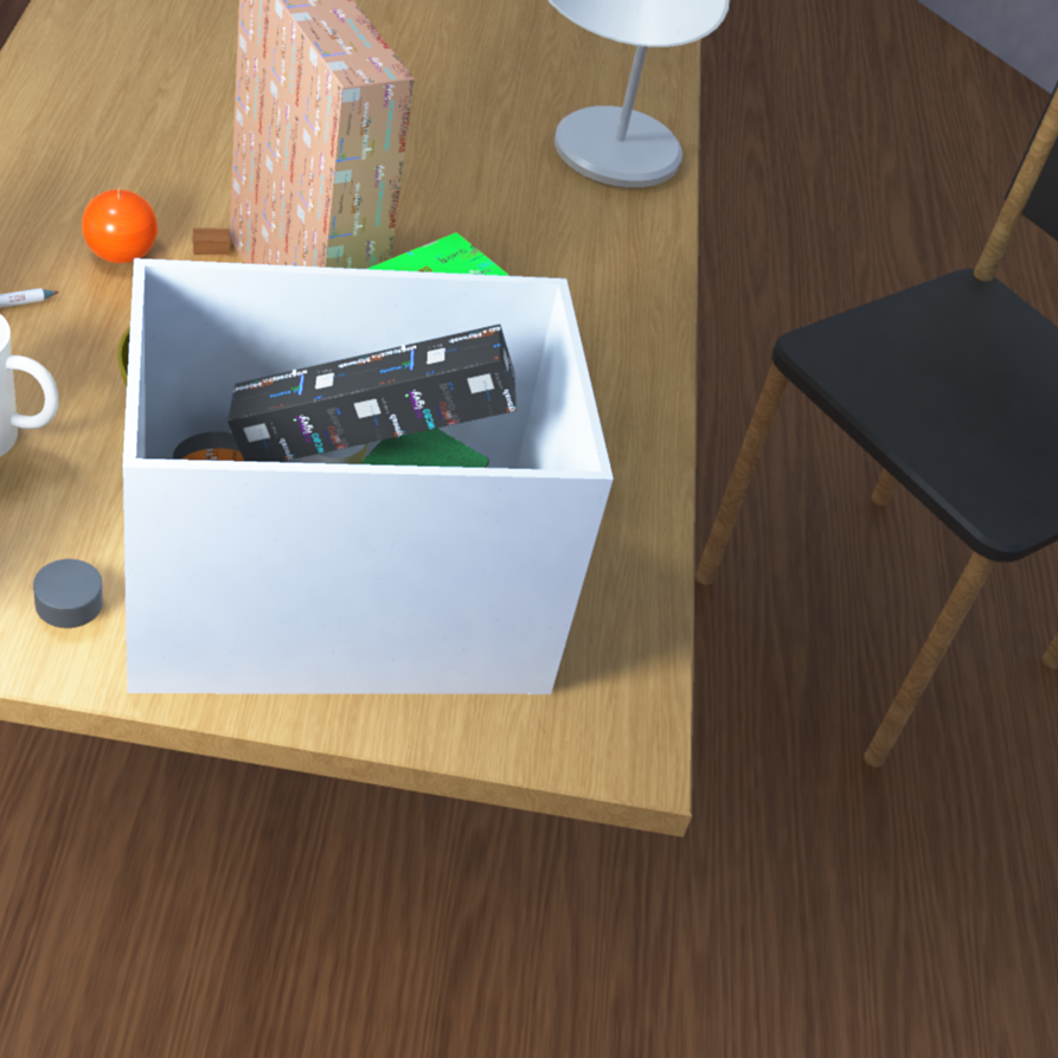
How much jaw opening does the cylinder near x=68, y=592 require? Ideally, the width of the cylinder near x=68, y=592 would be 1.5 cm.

Roughly 4.7 cm.

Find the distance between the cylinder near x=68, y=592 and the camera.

It's 114.6 cm away.

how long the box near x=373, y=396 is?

I'd put the box near x=373, y=396 at 19.4 cm.

